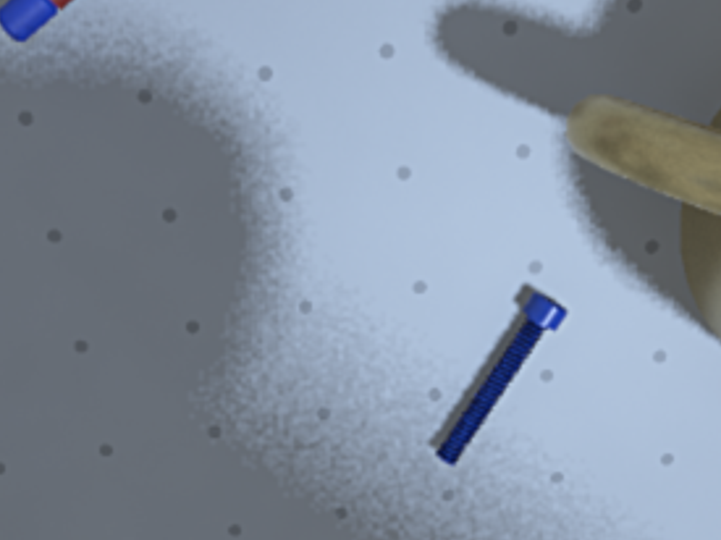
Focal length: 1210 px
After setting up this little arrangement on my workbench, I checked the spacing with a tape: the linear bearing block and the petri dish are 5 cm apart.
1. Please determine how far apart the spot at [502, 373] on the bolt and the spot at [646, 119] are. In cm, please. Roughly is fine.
8 cm
